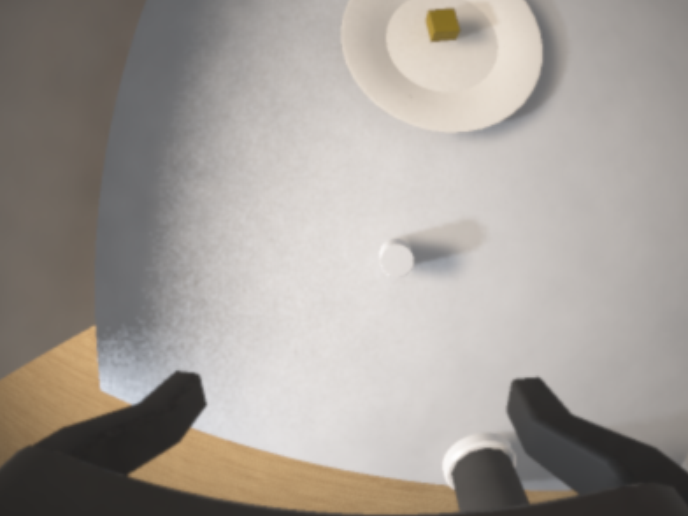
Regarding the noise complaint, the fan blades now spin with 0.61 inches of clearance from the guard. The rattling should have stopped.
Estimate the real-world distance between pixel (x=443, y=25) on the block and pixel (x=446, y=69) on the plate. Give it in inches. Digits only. 2
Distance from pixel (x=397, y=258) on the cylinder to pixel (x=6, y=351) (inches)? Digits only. 22
